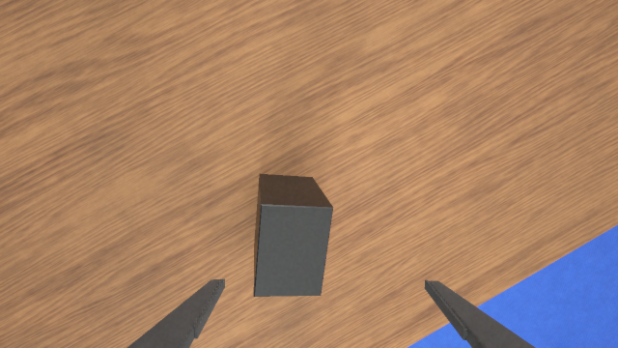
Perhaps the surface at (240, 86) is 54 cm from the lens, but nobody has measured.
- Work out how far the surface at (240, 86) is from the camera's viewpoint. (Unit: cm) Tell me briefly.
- Relative to the camera, the surface at (240, 86) sits at a depth of 24.1 cm.
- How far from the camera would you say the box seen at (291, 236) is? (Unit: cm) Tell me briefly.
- Measured from the camera, the box seen at (291, 236) is 19.8 cm away.
